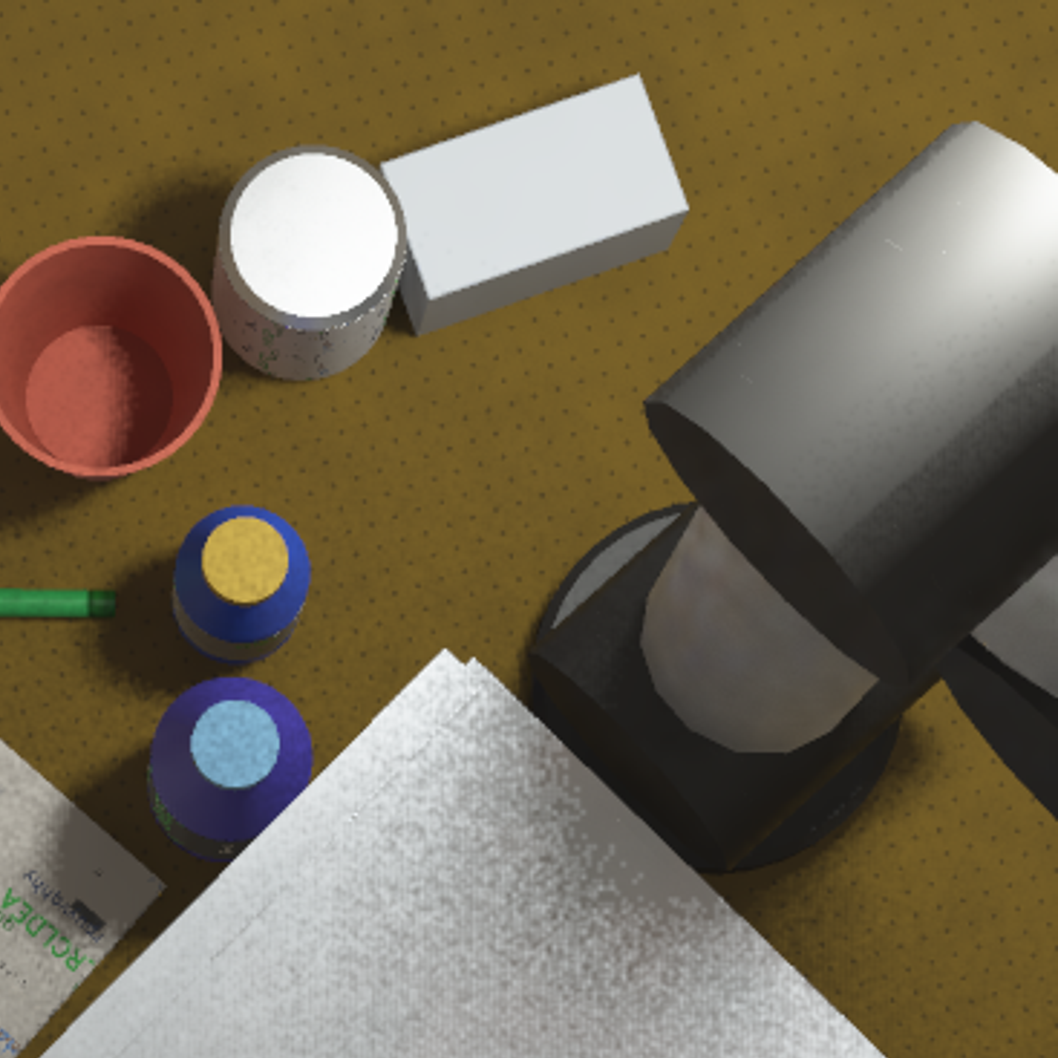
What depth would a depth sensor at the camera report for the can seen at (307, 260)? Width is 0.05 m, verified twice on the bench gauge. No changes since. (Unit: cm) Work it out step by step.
Actual size ≈ 5.0 cm, as given
Endpoints: (216, 240), (395, 284)
Apparent size = √((395 − 216)² + (284 − 240)²) = 184 px
Focal length ≈ 6210 px
Distance = focal length × actual size ÷ apparent size = 6210 × 5.0 ÷ 184 = 168.8 cm
